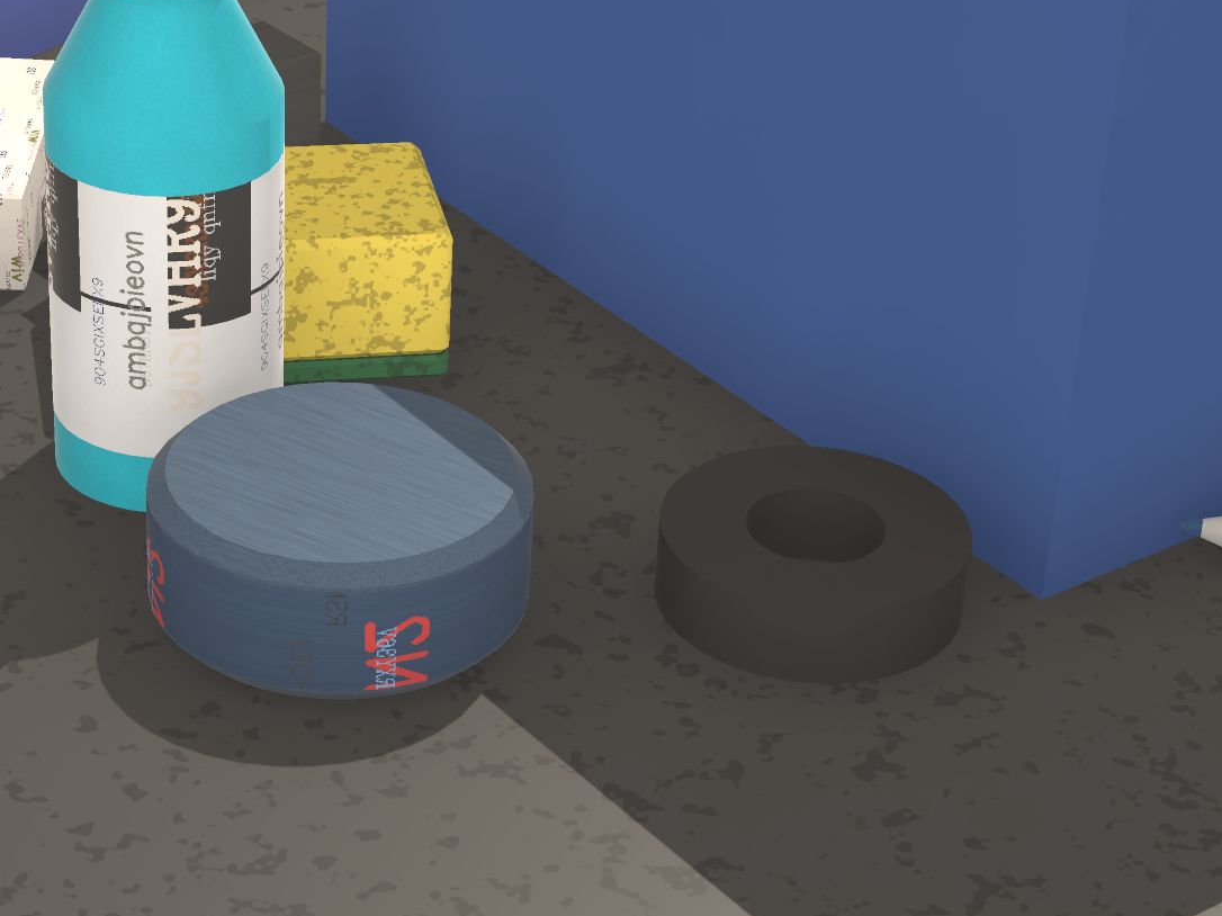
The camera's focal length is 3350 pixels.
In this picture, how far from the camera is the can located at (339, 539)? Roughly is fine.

It's 71 cm away.

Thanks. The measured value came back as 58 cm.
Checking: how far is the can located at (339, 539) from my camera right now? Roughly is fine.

No need to estimate: it's 58 cm.

